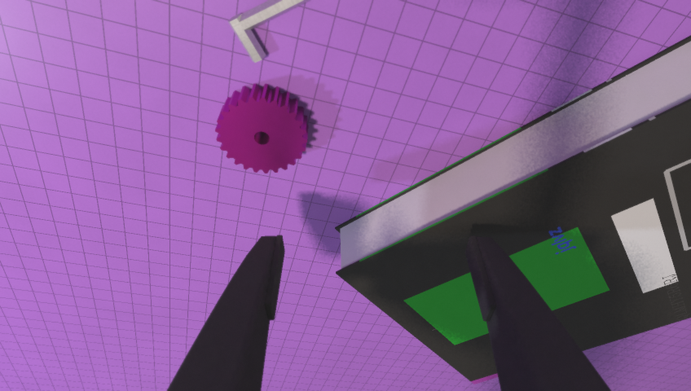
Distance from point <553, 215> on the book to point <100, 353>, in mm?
287

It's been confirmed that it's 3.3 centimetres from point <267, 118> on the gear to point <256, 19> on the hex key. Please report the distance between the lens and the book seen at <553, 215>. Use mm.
159

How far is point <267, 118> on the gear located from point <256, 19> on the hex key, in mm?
33

